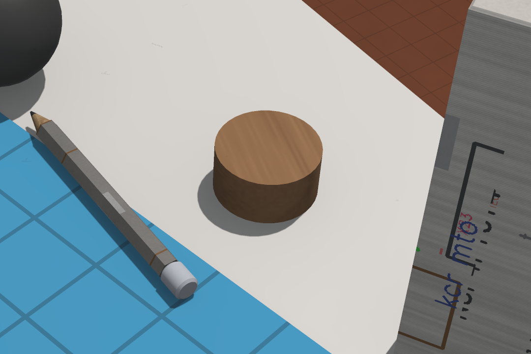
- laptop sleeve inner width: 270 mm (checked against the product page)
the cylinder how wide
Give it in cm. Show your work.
Depth ~ 50.2 cm
Opposite edges: (213, 164), (320, 169)
Apparent size = sqrt((320 - 213)**2 + (169 - 164)**2) = 107 px
Focal length ~ 1280 px
True size = depth * apparent size / focal length = 50.2 * 107 / 1280 = 4.2 cm
